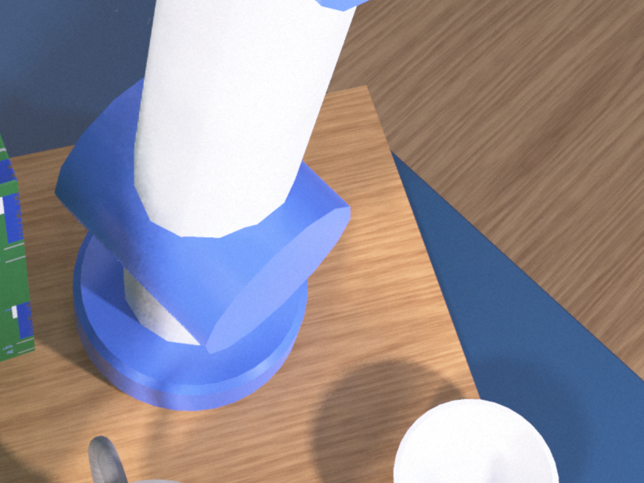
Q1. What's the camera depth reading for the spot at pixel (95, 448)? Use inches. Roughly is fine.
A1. 26 in

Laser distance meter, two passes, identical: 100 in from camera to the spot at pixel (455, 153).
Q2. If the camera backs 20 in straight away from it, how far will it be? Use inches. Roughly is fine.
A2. 120 in

